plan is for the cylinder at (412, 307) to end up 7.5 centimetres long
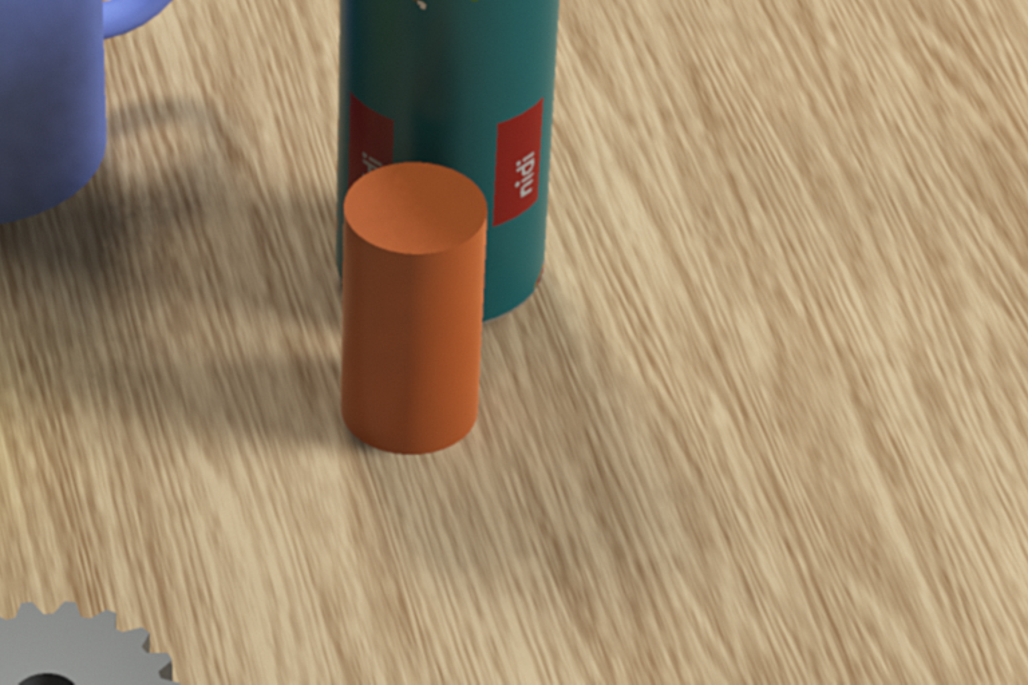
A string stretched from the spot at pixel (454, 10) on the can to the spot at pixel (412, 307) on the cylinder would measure 7 centimetres.
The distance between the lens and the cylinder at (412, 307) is 97.2 centimetres.
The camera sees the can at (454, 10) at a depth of 96.9 centimetres.
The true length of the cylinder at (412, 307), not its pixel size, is 7.2 centimetres.
